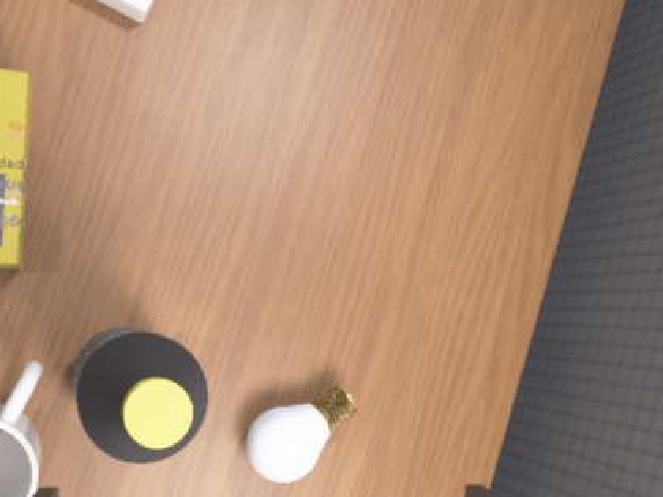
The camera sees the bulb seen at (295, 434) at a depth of 51.3 cm.
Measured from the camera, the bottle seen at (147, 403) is 33.4 cm away.
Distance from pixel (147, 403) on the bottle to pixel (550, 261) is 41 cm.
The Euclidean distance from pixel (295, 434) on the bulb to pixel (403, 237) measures 18 cm.
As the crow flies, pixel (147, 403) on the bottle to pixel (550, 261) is 41 cm.
